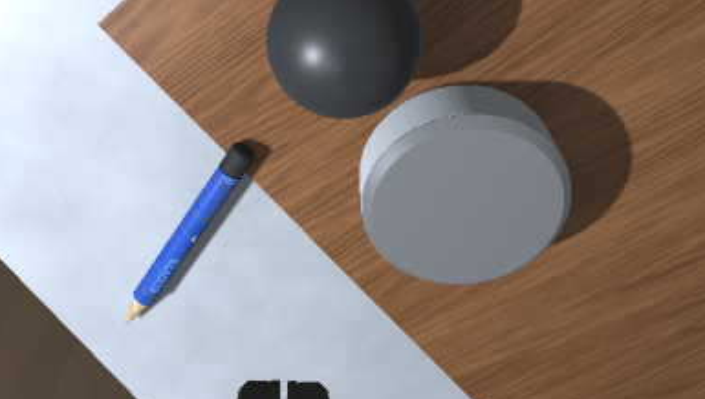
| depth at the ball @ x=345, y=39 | 8.2 inches |
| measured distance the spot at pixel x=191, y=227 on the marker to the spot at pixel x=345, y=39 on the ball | 5.4 inches |
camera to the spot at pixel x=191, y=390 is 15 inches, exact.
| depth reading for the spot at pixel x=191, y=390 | 15 inches |
